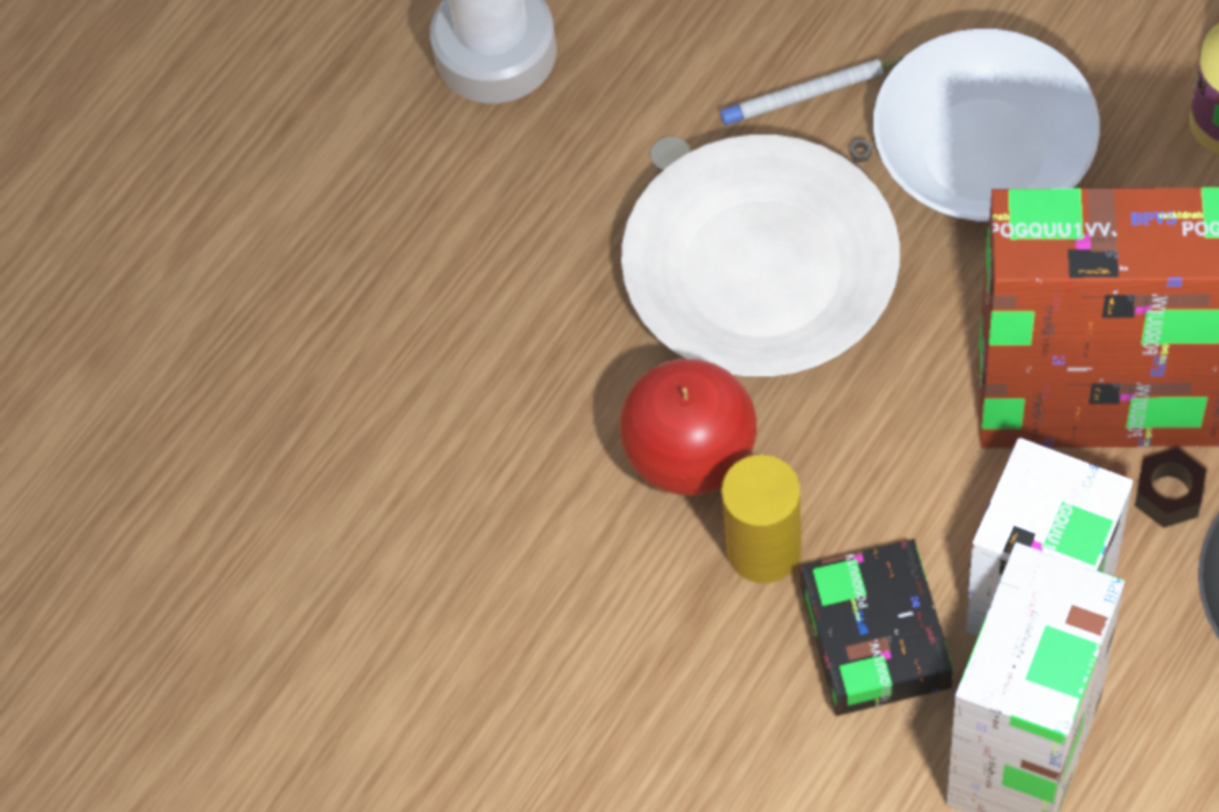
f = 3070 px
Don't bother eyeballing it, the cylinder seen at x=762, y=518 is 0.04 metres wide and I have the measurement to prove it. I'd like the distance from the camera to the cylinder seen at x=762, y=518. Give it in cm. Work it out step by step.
True size ~ 4.0 cm (from the question)
Edge pixels: (725, 520), (800, 517)
Apparent size = sqrt((800 - 725)**2 + (520 - 517)**2) = 75 px
Distance from the camera = focal length * true size / apparent size = 3070 * 4.0 / 75 = 163.7 cm
